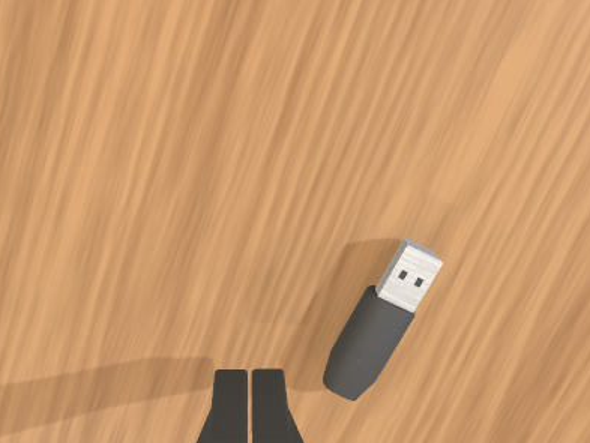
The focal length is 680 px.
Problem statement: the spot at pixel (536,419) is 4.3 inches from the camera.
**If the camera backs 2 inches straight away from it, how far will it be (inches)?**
6.3 inches

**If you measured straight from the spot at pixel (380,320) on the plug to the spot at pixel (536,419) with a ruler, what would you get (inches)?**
1.3 inches

